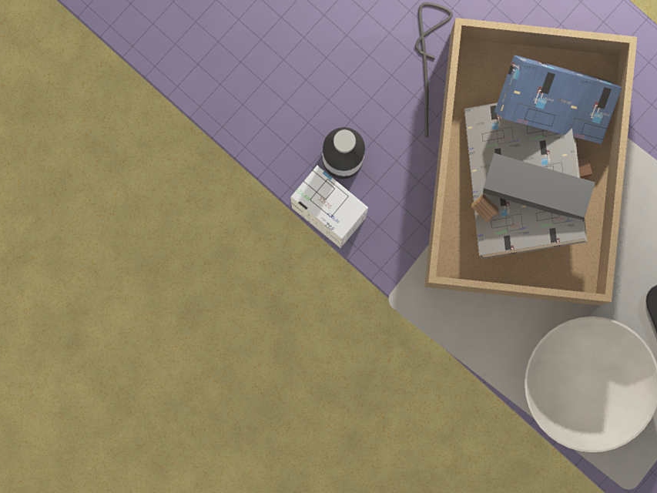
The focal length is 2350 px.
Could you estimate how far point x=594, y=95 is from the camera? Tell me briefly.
That's 3.38 m.
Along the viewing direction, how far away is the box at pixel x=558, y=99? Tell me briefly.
The camera is 3.36 m from the box at pixel x=558, y=99.
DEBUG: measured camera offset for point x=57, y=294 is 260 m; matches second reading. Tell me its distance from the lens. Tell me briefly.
260 m can't be right. It looks like about 4.25 m.
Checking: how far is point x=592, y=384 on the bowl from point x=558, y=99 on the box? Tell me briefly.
0.42 m
